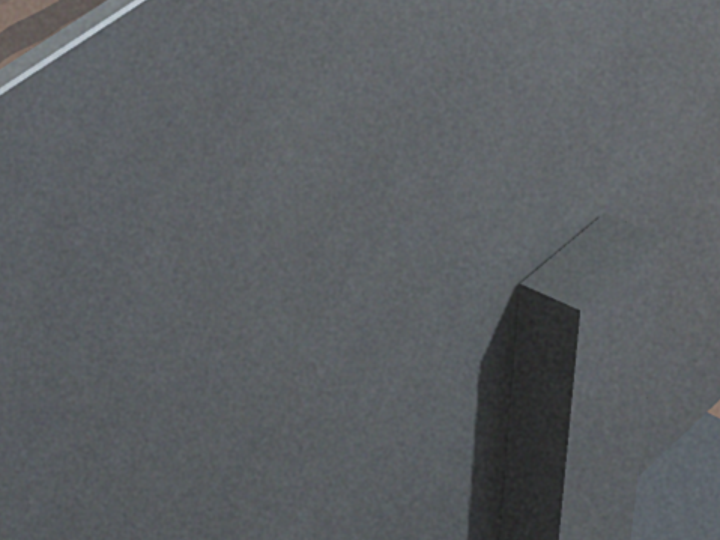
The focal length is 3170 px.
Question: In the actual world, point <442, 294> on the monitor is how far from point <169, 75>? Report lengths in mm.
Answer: 219

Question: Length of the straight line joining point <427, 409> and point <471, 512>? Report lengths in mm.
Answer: 77

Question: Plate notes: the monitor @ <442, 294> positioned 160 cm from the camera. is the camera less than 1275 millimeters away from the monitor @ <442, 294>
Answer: no

